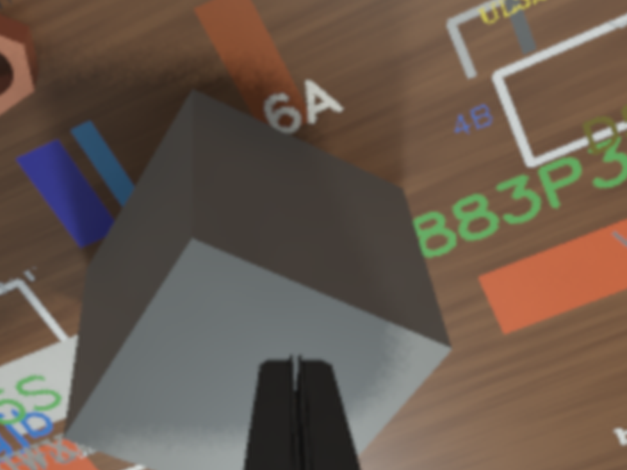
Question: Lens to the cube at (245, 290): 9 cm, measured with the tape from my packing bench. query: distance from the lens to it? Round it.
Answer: 9 cm, going by the figure you gave.

